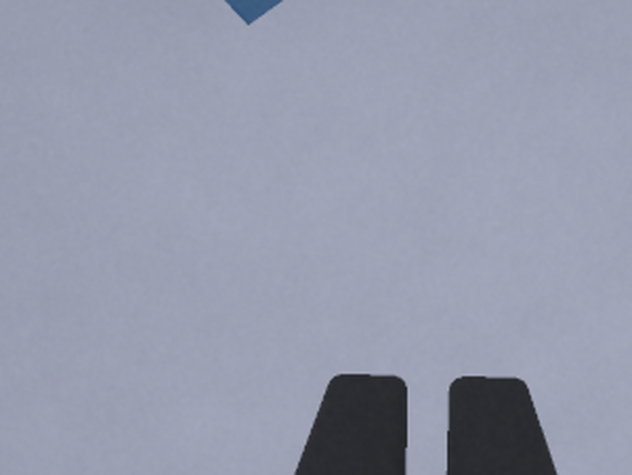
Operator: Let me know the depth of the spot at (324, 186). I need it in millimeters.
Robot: 241 mm
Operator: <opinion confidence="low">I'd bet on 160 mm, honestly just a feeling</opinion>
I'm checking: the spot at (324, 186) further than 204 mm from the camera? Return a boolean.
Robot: true
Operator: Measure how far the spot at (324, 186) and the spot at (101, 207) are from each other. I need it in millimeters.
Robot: 54 mm
